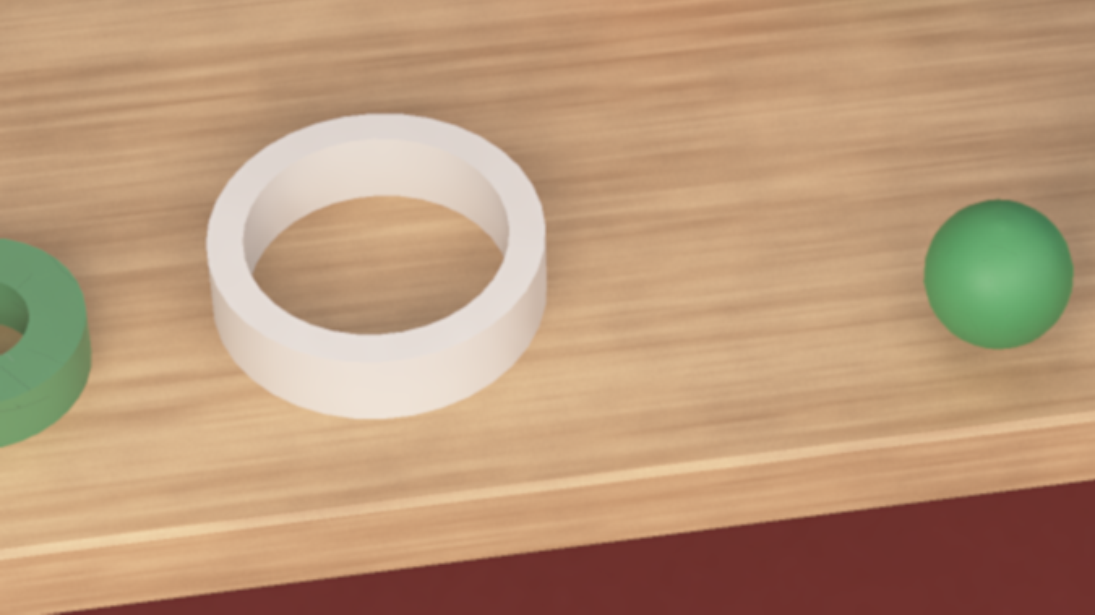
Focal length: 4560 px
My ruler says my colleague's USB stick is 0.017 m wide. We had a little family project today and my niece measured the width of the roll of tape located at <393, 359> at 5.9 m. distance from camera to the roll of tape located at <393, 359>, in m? around 1.27 m
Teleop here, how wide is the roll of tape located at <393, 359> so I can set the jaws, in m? Roughly 0.09 m. The 5.9 m figure must have the wrong number or unit.
